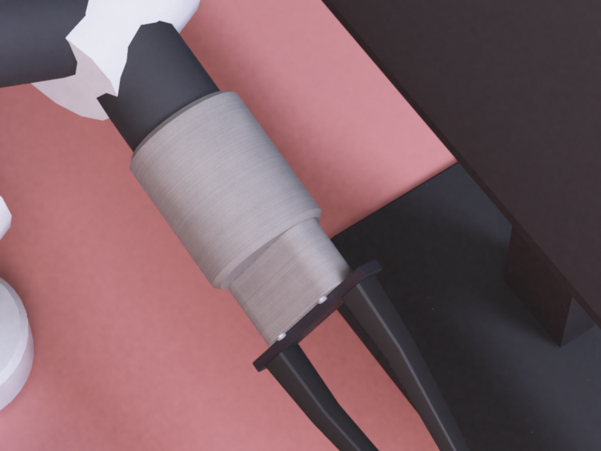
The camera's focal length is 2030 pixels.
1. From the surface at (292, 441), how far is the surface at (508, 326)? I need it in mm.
145 mm or so.
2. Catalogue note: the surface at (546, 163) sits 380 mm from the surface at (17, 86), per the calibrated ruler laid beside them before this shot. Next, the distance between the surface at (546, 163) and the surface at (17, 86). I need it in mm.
Straight line: 380 mm.
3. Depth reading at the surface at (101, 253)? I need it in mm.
It's 1175 mm away.
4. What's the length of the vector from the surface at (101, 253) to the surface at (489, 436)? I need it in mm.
Straight line: 249 mm.
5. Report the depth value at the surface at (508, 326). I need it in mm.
Depth: 1140 mm.
